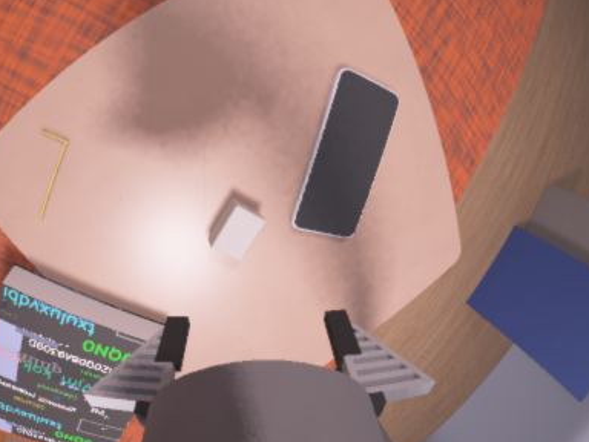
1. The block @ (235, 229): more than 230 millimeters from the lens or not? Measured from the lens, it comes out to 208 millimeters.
No.
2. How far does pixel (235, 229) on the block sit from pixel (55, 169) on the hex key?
127 millimeters.
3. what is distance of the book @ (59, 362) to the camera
174 millimeters.
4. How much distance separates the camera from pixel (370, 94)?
221 millimeters.
